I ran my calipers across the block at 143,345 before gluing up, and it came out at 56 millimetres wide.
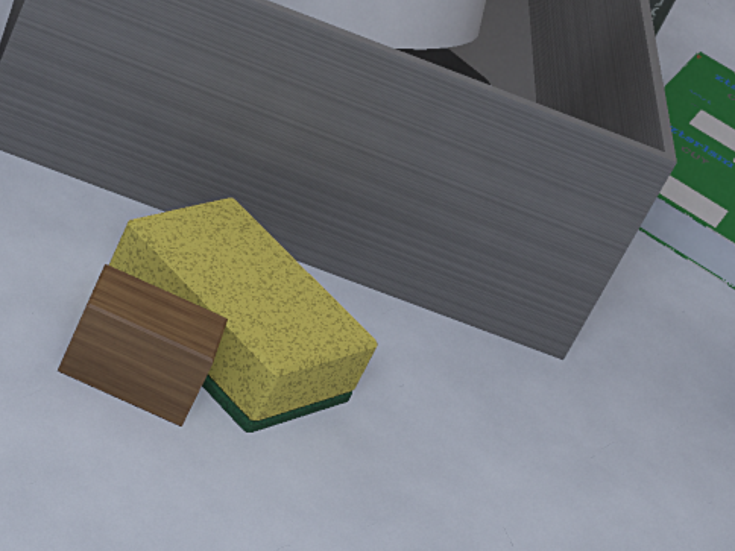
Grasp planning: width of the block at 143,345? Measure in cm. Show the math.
Real size = 5.6 cm (your figure)
There's nothing to calculate: the width is 5.6 cm.
